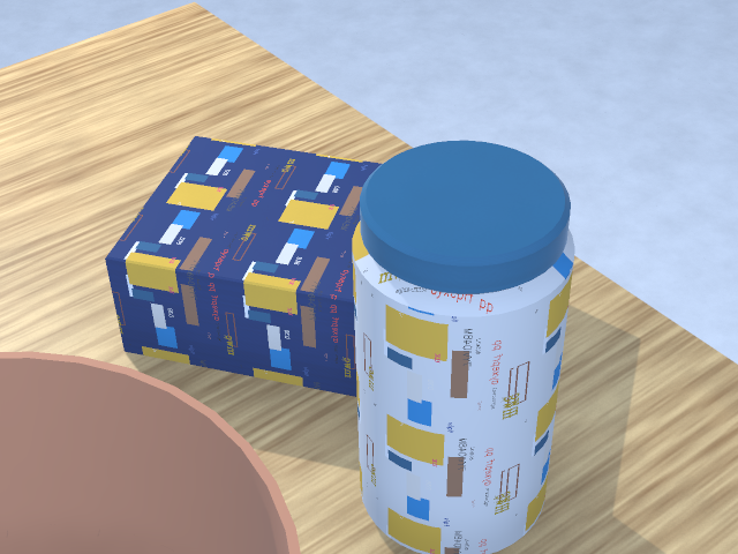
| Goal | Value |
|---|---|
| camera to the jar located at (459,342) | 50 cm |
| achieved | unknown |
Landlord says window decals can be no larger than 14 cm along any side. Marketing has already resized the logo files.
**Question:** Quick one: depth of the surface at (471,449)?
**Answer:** ~40.3 cm

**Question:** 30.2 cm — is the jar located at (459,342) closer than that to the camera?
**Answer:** no

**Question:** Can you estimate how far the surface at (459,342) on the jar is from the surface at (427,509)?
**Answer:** ~8.6 cm

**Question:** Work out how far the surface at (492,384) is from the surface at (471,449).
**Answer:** ~3.1 cm

